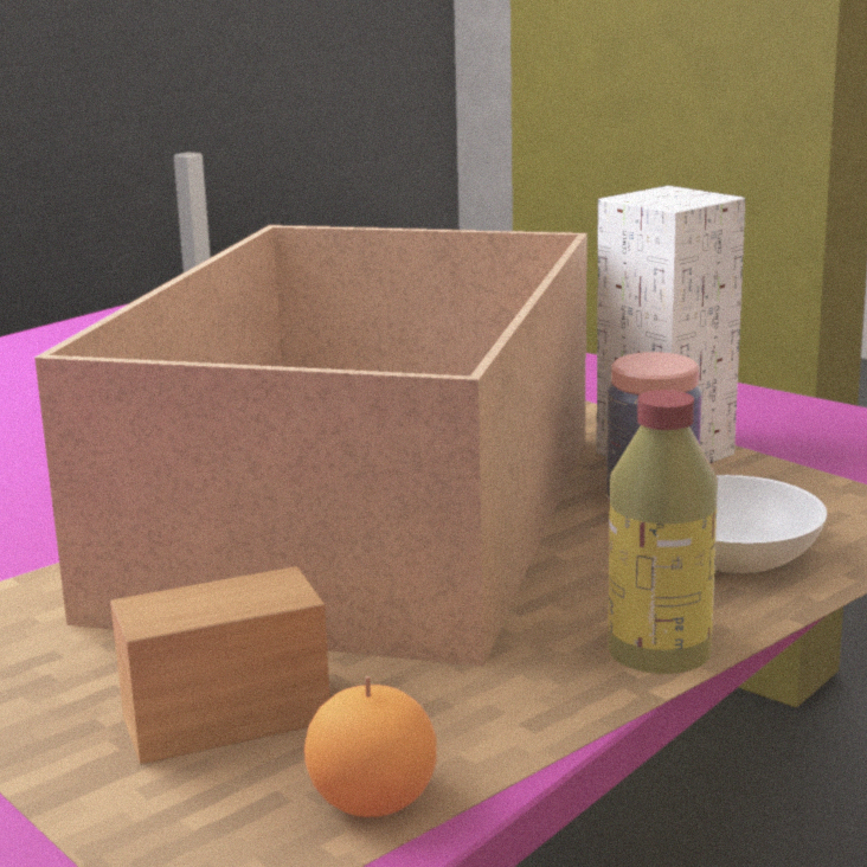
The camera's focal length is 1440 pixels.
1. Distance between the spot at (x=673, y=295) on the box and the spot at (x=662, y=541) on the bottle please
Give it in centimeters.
30.4 cm
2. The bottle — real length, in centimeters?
15.8 cm
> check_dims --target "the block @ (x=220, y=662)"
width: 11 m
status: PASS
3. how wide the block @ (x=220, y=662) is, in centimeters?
It looks closer to 10.6 cm, so I'd double-check that 11 m.
